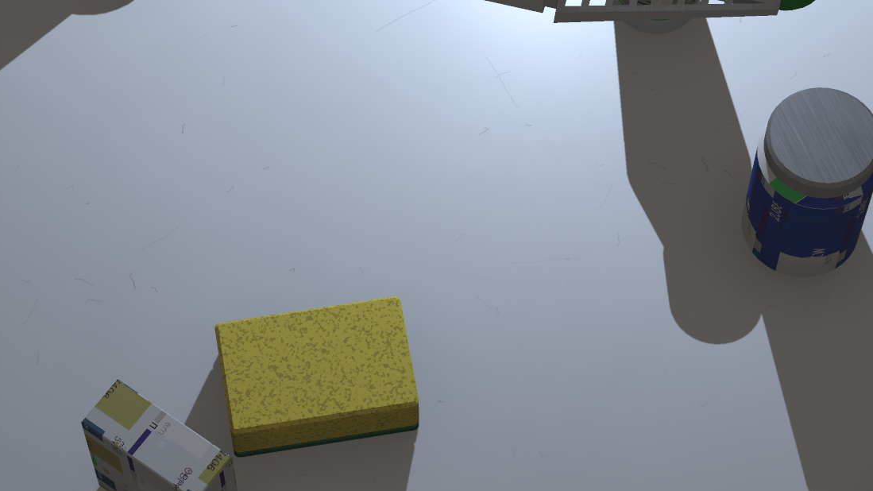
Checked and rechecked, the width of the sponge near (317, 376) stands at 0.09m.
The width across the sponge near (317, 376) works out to 0.09m.
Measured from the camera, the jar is 1.3m away.
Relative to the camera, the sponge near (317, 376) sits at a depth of 1.34m.
